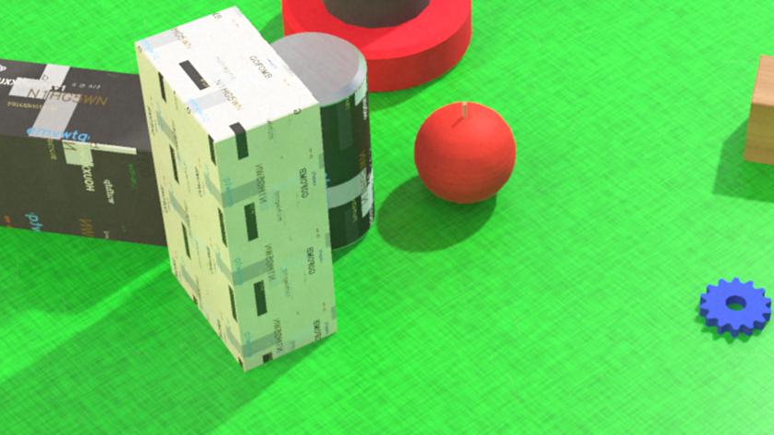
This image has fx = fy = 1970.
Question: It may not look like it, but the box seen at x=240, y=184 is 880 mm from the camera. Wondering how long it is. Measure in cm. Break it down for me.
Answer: Distance ≈ 88.0 cm (given)
Edges: (216, 13), (273, 358)
Size in pixels = √((273 - 216)² + (358 - 13)²) = 350 px
Physical size = distance × size in pixels / focal length = 88.0 × 350 / 1970 = 15.6 cm
